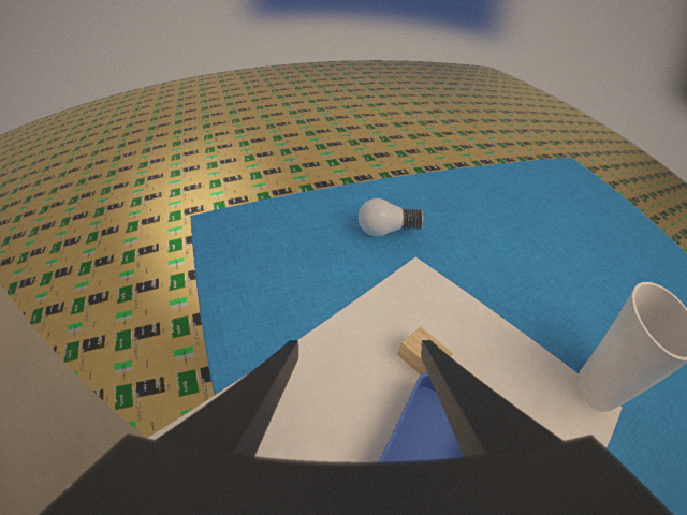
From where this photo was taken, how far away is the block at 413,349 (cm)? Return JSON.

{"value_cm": 29.2}

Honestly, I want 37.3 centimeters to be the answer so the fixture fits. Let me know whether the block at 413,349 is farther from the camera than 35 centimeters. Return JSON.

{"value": false}

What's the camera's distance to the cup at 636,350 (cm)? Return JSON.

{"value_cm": 20.5}

